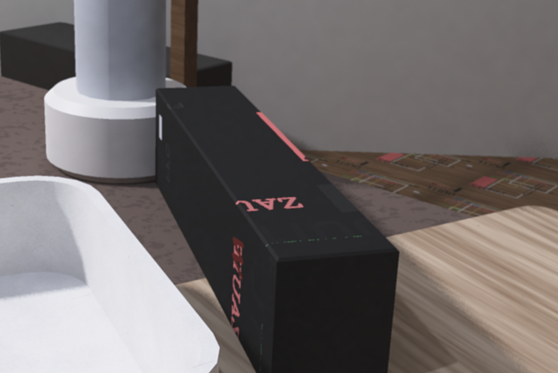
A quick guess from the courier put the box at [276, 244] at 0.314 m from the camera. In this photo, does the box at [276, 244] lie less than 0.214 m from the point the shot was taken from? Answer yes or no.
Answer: no
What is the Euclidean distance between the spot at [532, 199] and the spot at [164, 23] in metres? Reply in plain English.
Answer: About 2.362 m, straight-line.
